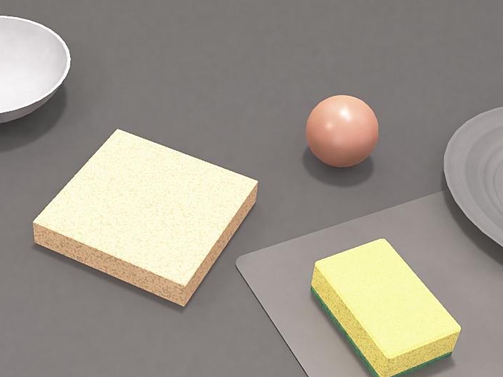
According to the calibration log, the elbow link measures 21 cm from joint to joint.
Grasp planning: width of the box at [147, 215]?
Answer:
Approximately 14.8 cm
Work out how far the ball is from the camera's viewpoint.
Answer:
Approximately 86 cm
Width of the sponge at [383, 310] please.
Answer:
Approximately 7.4 cm
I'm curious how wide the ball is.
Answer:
Approximately 6.4 cm
